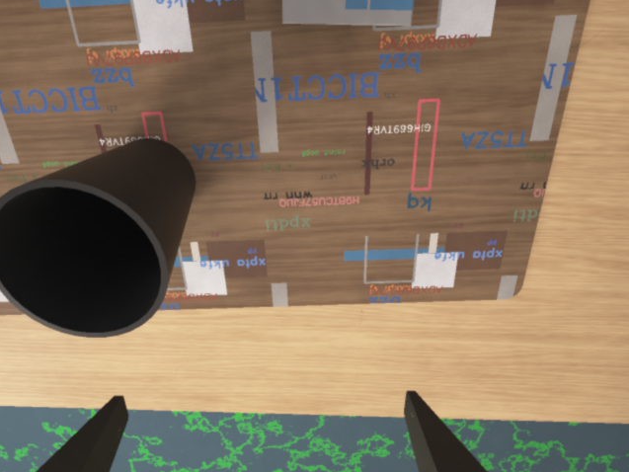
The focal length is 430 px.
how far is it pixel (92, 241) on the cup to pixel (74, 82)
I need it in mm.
98 mm
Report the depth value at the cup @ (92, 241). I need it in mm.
240 mm
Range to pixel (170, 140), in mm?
268 mm
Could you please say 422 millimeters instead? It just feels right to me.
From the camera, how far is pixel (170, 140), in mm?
268 mm
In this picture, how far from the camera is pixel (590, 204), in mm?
302 mm
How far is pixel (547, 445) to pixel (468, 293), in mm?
1452 mm
